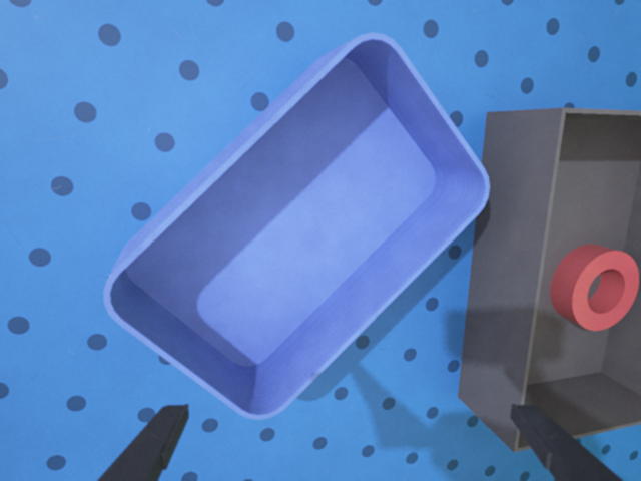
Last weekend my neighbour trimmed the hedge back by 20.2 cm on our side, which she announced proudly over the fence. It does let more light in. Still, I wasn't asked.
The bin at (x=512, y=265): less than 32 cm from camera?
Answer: Yes.
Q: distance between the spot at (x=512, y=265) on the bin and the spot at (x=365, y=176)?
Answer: 9.7 cm.
